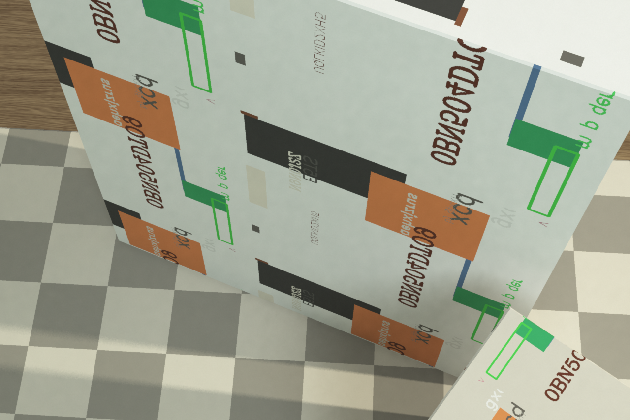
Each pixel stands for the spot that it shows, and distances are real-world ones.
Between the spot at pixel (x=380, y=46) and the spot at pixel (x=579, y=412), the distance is 15.7 centimeters.
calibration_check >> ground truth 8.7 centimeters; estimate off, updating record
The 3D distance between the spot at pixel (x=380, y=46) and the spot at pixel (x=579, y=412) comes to 8.7 centimeters.
